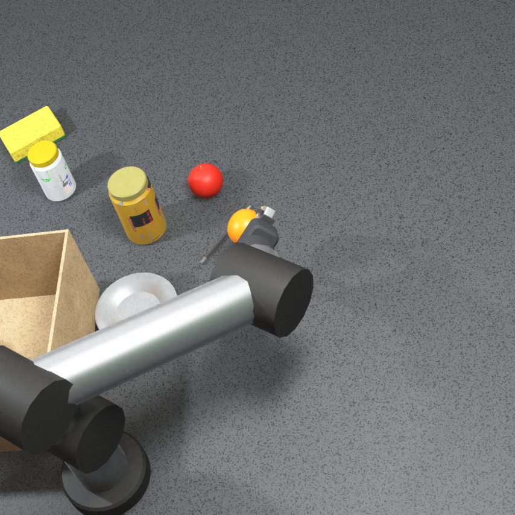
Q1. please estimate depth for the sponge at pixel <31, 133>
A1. 2.01m, roughly.

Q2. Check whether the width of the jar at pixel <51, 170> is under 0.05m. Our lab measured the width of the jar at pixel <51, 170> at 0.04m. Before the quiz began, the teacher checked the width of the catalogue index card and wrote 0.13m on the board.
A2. yes

